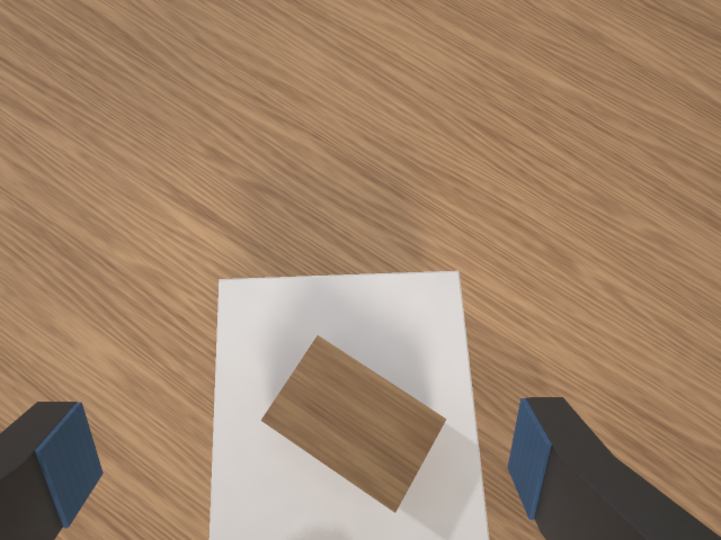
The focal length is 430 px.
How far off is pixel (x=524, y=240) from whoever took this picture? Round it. 23 cm
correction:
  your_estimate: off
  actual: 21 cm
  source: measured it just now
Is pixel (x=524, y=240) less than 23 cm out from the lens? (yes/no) yes
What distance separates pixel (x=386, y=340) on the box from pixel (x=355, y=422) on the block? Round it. 3 cm
